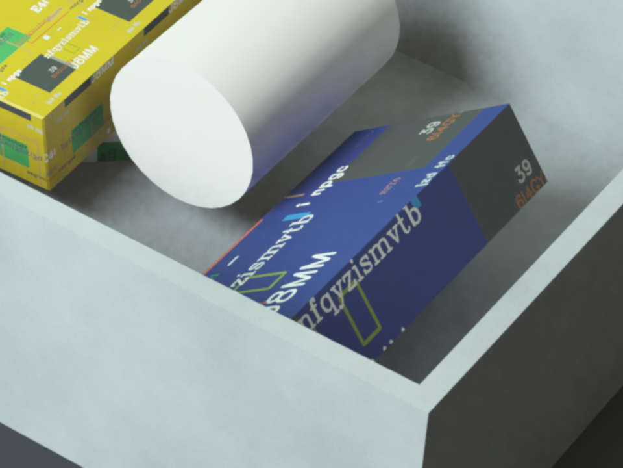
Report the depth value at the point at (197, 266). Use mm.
1288 millimetres.
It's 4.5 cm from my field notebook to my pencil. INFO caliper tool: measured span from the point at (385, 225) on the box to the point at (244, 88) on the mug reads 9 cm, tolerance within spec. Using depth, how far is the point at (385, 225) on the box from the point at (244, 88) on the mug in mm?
90 millimetres.
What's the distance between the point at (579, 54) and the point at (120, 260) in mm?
302 millimetres.
